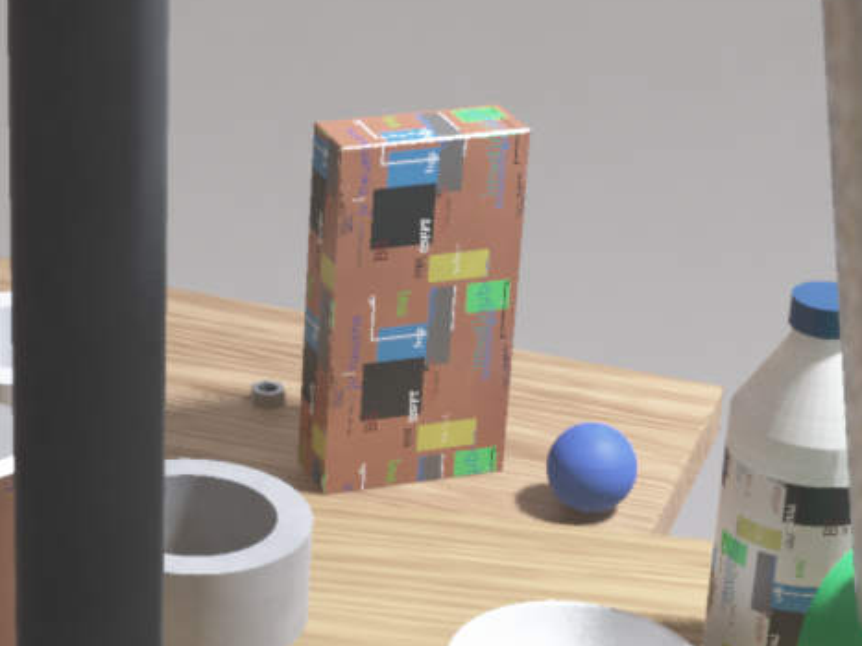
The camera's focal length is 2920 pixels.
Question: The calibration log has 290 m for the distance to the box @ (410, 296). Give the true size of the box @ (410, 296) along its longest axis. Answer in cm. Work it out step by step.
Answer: 290 m can't be right, so I'll go by the picture.
Depth ≈ 138.7 cm
Endpoints: (404, 482), (422, 114)
Size in pixels = sqrt((422 - 404)^2 + (482 - 114)^2) = 368 px
Real size = depth * size in pixels / focal length = 138.7 * 368 / 2920 = 17.5 cm
